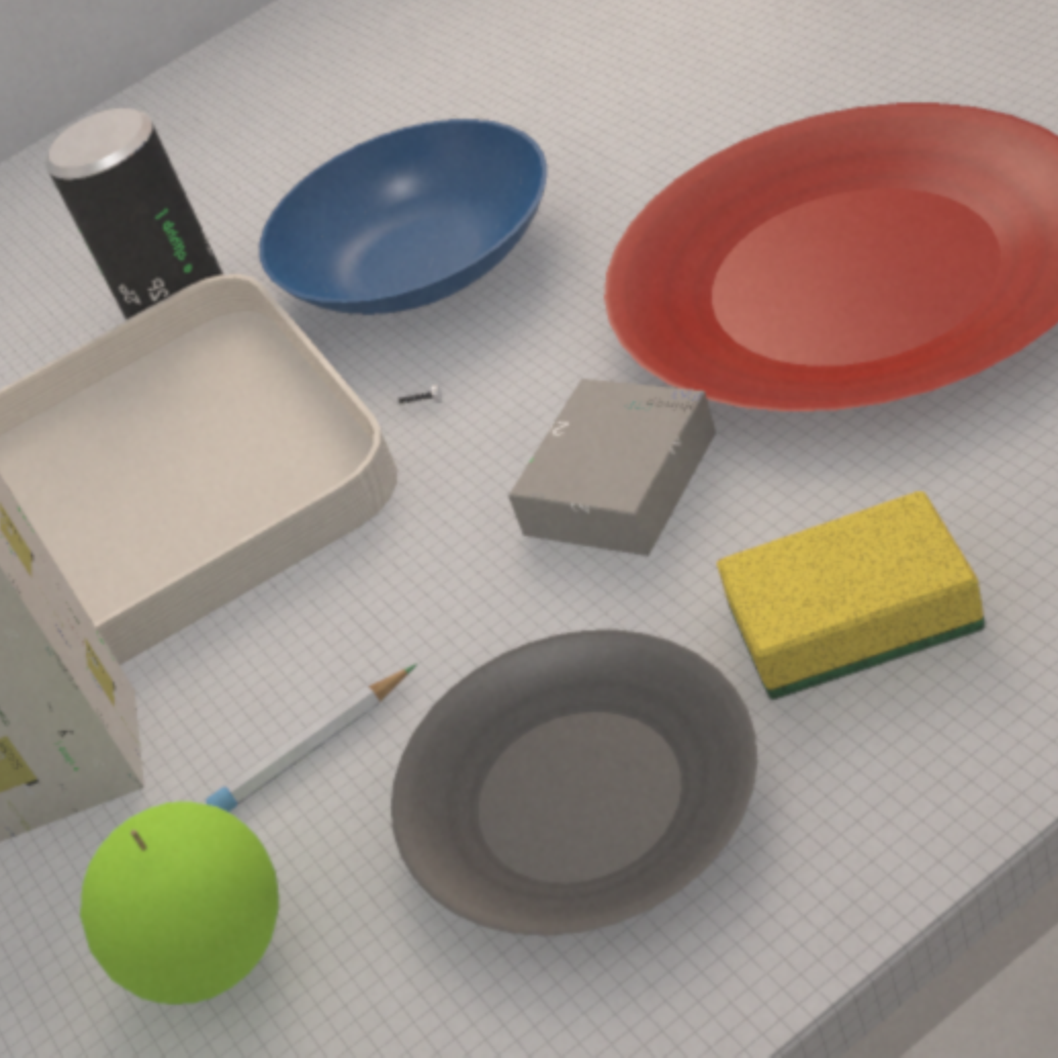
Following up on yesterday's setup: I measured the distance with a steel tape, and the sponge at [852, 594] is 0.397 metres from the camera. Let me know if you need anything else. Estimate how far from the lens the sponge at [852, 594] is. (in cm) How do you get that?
Distance from the camera ≈ 39.7 cm (your figure)
No estimate is needed, so the answer is 39.7 cm.
